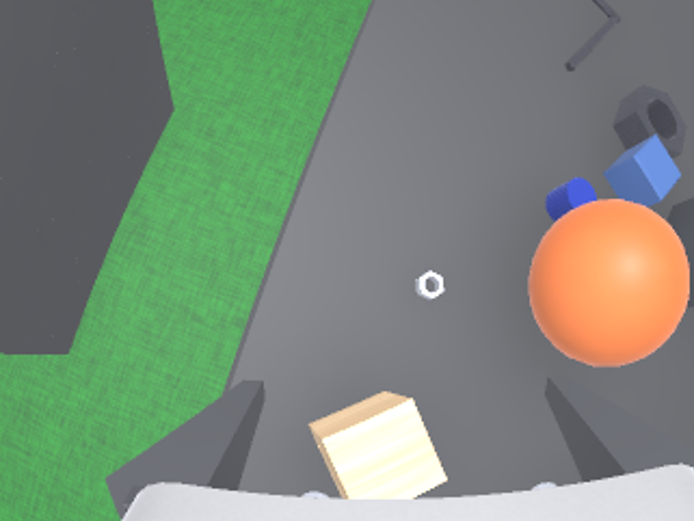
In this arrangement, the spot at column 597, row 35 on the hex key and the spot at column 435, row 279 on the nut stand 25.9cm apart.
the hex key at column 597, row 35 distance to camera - 33.2cm
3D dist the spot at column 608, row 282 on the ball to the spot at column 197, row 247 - 115.6cm
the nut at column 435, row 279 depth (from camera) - 26.5cm
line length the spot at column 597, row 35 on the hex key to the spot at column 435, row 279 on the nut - 25.9cm
